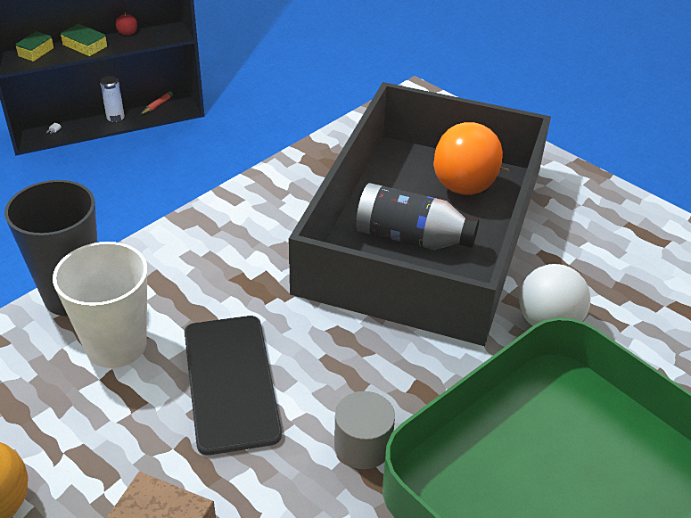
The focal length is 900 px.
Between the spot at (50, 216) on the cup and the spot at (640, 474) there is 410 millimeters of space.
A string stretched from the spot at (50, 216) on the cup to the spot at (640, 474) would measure 410 millimeters.
